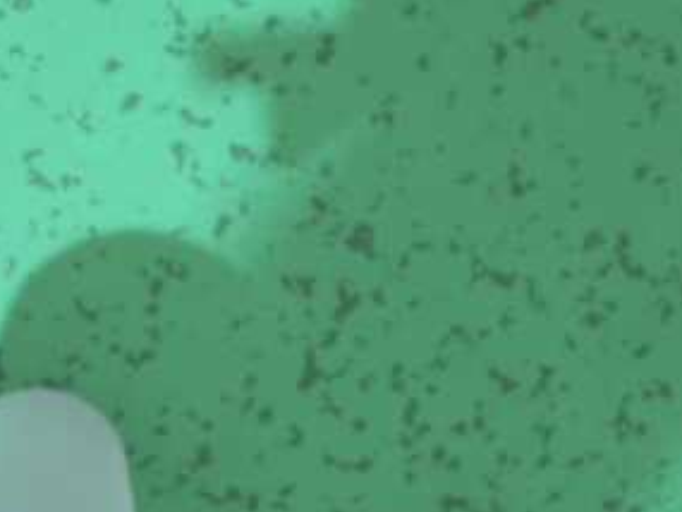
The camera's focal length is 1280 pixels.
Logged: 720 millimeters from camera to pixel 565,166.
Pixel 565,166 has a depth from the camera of 720 millimeters.
